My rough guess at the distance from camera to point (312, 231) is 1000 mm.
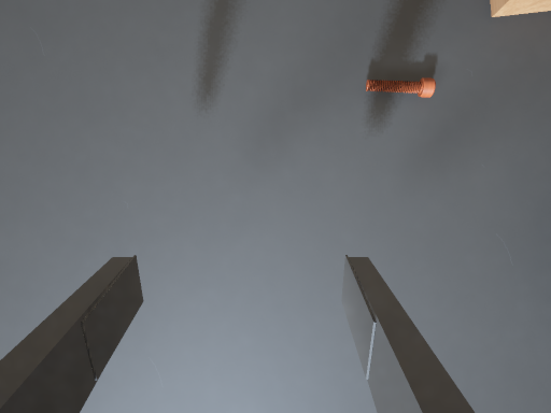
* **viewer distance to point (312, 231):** 150 mm
